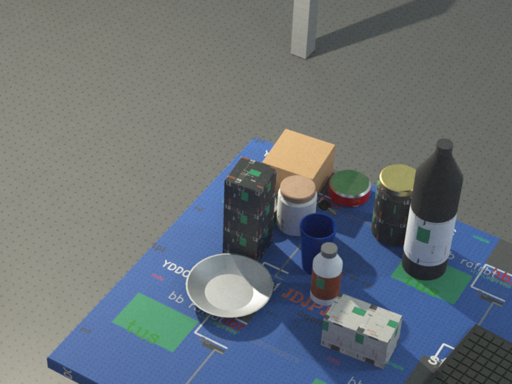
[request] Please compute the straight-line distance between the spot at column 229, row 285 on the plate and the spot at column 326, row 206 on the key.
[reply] 0.3 metres
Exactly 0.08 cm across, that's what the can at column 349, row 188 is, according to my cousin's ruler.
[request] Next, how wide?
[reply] I think there's been a mix-up: it looks like 0.08 metres, not 0.08 cm.
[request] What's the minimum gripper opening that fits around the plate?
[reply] 0.16 metres
